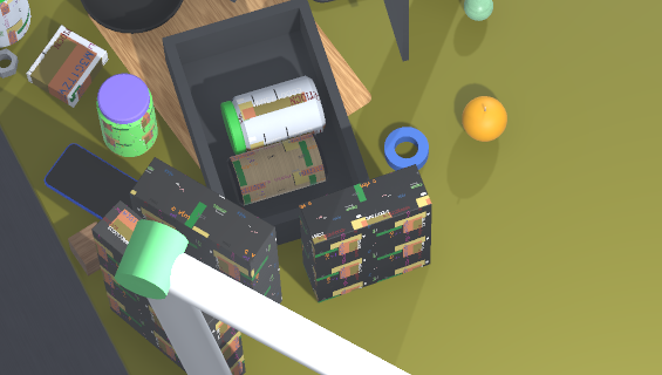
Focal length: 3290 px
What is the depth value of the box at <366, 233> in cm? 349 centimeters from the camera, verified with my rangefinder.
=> You said it's 349 centimeters.
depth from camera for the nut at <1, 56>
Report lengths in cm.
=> That's 374 centimeters.
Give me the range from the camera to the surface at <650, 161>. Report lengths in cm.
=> It's 369 centimeters away.
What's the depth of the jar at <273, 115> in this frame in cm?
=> It's 365 centimeters away.
